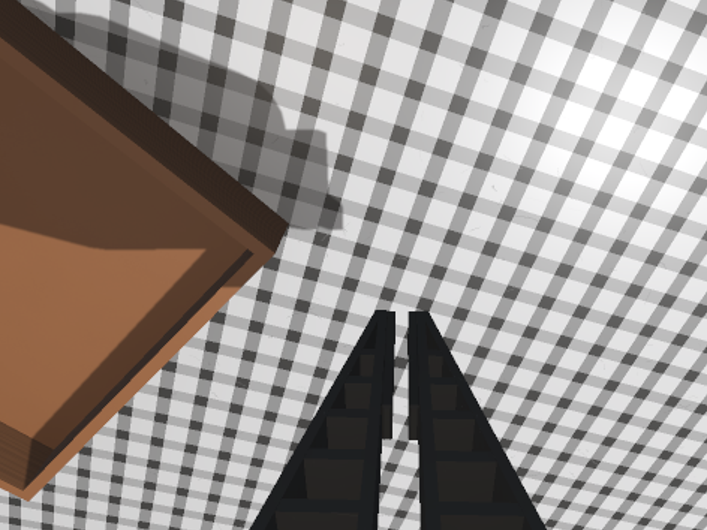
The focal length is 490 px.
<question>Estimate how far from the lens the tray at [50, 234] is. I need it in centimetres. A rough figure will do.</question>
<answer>18</answer>
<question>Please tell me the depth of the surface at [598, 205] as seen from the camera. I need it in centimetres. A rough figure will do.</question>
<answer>16</answer>
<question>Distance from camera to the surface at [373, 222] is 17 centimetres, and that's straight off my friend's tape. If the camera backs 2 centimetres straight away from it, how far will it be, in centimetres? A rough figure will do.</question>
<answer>19</answer>
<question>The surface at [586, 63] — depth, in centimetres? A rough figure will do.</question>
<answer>14</answer>
